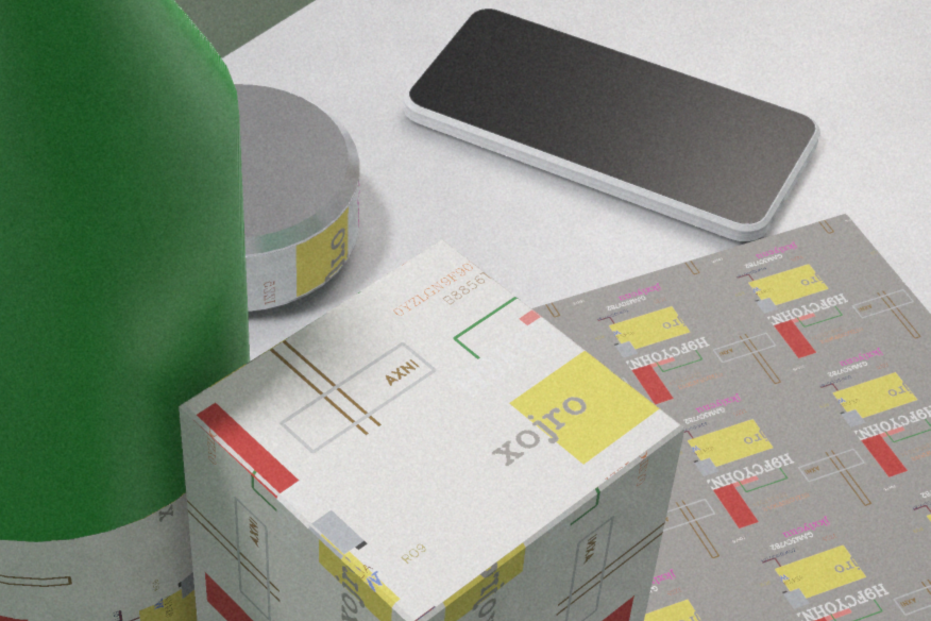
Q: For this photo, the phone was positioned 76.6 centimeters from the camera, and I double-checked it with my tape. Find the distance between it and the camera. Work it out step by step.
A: Depth = 76.6 cm (given)
There's nothing to calculate: the depth is 76.6 cm.
